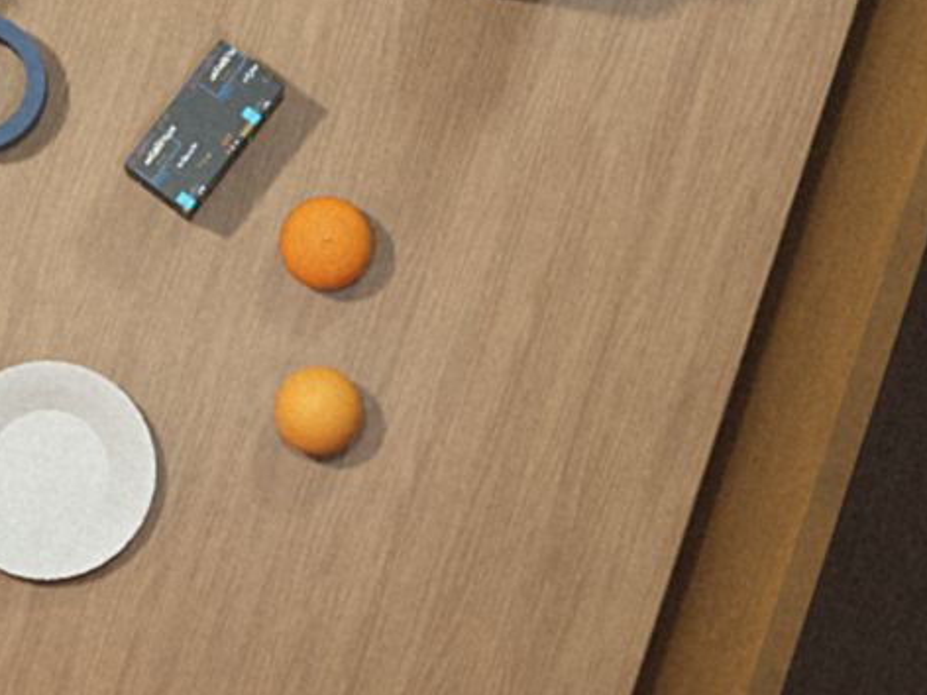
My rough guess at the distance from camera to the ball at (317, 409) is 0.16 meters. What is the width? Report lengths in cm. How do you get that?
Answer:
Depth ≈ 312.8 cm
Endpoints: (287, 440), (348, 379)
Apparent size = sqrt((348 - 287)^2 + (440 - 379)^2) = 86 px
Focal length ≈ 4180 px
True size = depth * apparent size / focal length = 312.8 * 86 / 4180 = 6.4 cm
